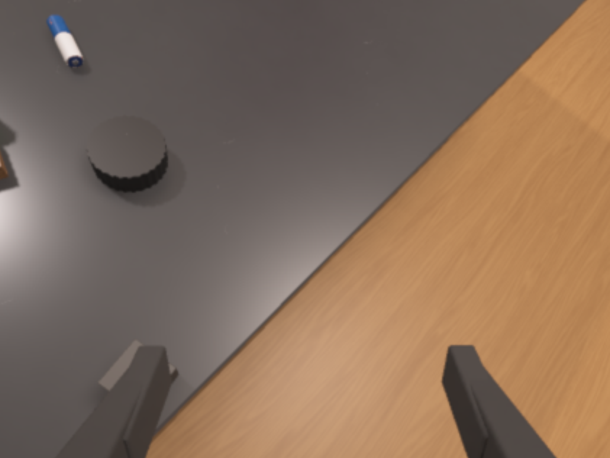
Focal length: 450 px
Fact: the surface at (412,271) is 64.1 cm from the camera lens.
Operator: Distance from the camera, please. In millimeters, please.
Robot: 641mm
